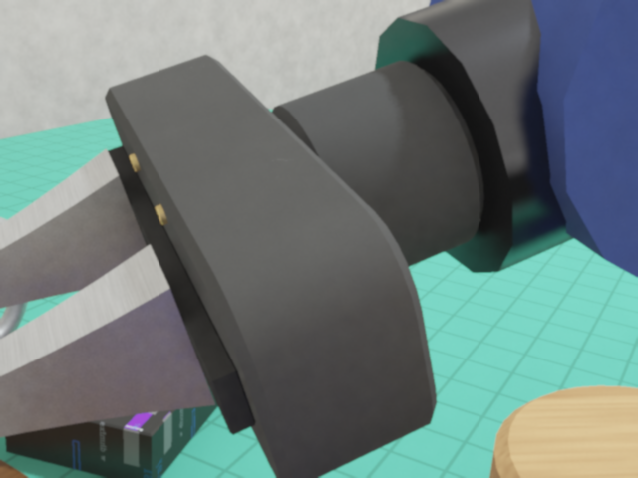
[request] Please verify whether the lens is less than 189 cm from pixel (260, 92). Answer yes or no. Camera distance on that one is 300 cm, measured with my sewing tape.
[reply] No
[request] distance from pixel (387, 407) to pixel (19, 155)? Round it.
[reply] Approximately 70 cm
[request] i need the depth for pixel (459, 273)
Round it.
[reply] Approximately 56 cm
